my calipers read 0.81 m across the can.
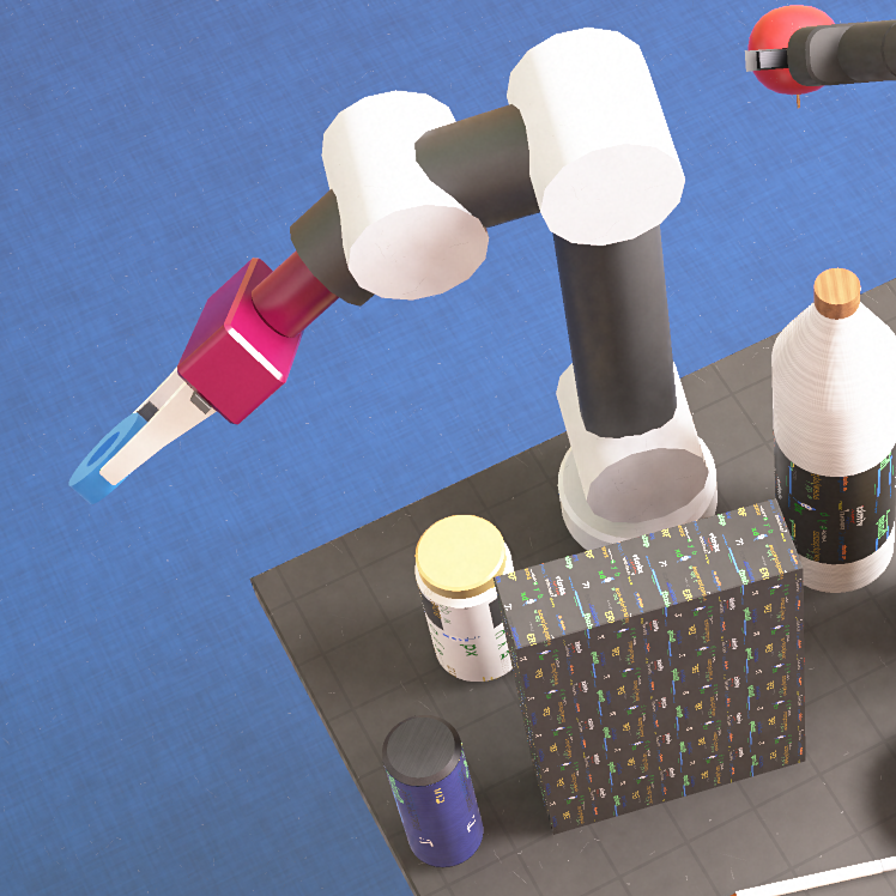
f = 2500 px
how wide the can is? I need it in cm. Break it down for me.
0.81 m can't be right, so I'll go by the picture.
Depth ≈ 167.0 cm
Endpoints: (395, 801), (471, 781)
Size in pixels = √((471 − 395)² + (801 − 781)²) = 79 px
Physical size = depth × size in pixels ÷ focal length = 167.0 × 79 ÷ 2500 = 5.3 cm
